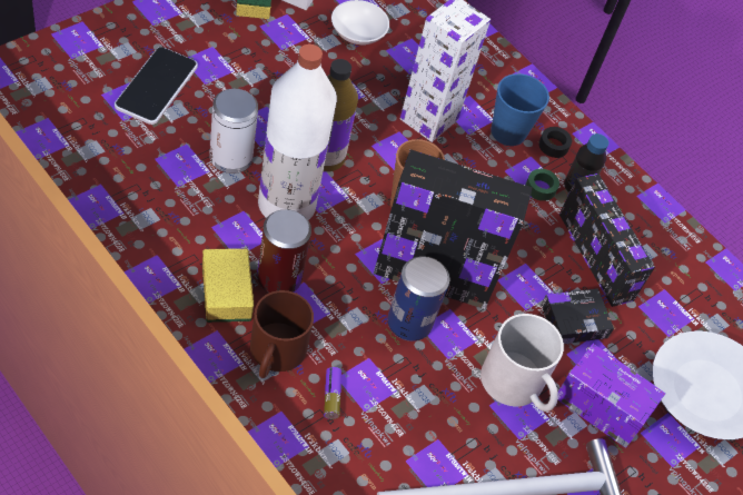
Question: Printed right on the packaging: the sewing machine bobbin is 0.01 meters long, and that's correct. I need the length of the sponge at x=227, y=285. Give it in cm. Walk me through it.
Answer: Depth ≈ 163.0 cm
Edges: (226, 249), (229, 321)
Size in the image = √((229 - 226)² + (321 - 249)²) = 72 px
Focal length ≈ 1160 px
Physical size = depth × size in the image / focal length = 163.0 × 72 / 1160 = 10.1 cm
